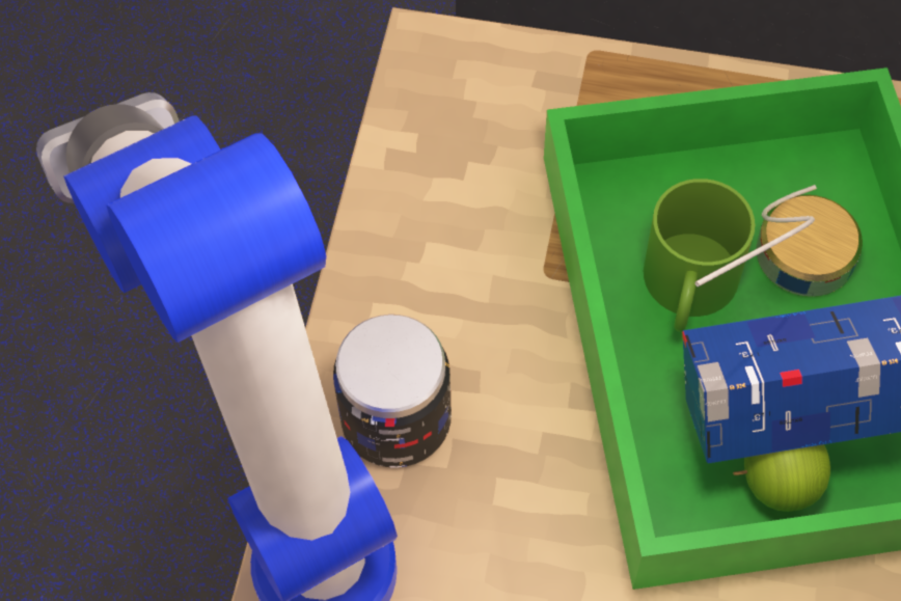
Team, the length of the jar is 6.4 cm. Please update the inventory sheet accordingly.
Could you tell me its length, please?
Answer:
6.4 cm
